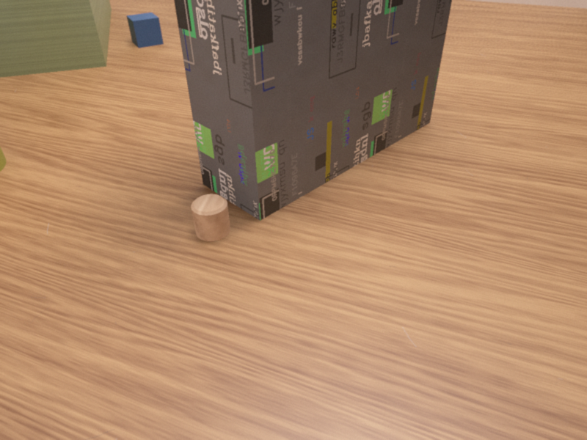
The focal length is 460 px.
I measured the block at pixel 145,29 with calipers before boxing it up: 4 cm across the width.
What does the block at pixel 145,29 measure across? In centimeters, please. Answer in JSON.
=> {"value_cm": 4}
